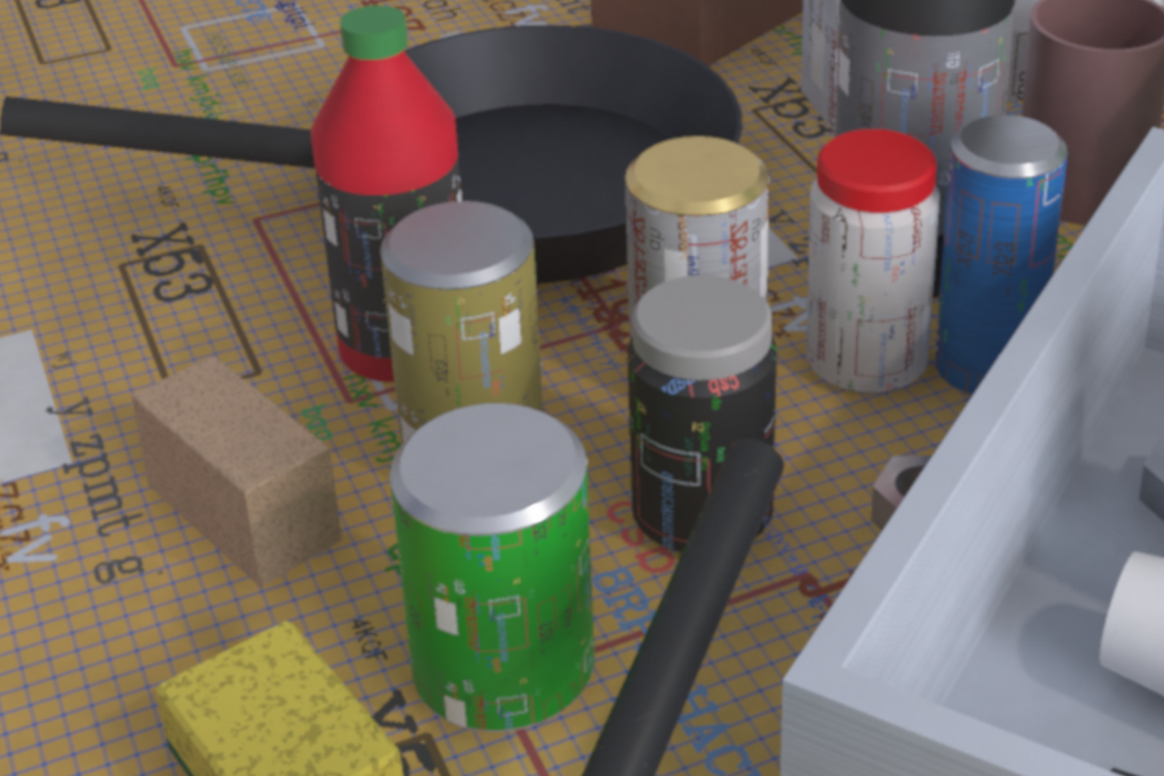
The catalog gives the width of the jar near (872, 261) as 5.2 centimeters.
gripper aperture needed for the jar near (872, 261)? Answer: 5.2 centimeters
